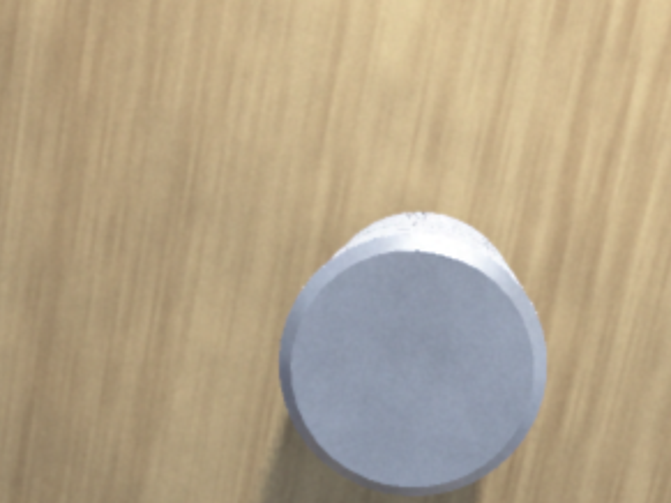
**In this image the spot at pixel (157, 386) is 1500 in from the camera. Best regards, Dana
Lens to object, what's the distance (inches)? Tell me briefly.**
About 15 in, going by the photo. Is 1500 in a typo?

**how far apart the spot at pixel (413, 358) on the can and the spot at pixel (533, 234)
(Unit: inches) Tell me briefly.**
Just about 4.8 in.

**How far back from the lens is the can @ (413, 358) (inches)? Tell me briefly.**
I'd say 10.2 in.

